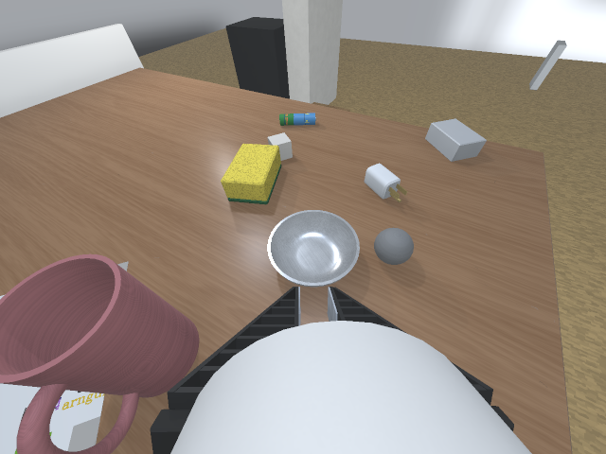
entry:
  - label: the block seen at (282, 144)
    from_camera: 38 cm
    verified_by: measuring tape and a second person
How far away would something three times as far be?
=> 114 cm
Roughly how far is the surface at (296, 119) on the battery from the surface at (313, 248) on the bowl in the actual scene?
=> approximately 30.4 cm
